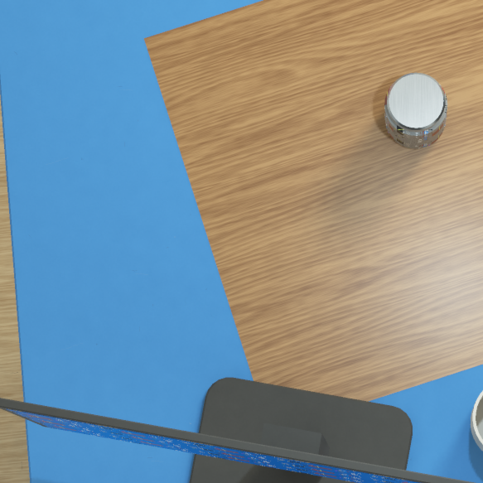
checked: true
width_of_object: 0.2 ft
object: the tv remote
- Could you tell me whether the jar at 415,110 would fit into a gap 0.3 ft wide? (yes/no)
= yes
